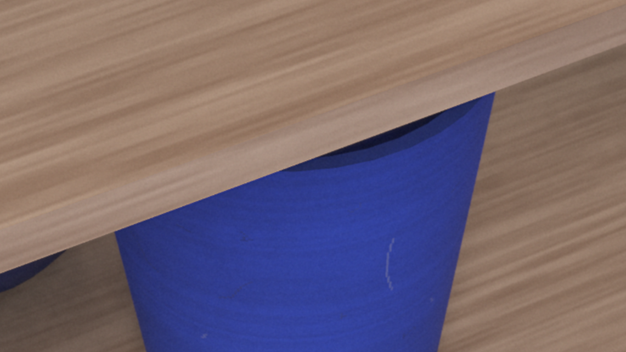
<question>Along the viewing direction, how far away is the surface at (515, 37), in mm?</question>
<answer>373</answer>
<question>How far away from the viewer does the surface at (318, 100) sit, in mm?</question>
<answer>363</answer>
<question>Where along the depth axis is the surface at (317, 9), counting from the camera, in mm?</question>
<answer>378</answer>
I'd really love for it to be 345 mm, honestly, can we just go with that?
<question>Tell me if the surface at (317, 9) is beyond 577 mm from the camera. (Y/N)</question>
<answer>N.</answer>
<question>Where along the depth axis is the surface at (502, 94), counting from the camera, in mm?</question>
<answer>575</answer>
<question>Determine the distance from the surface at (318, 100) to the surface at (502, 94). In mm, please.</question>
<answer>216</answer>
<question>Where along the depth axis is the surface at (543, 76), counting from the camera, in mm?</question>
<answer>579</answer>
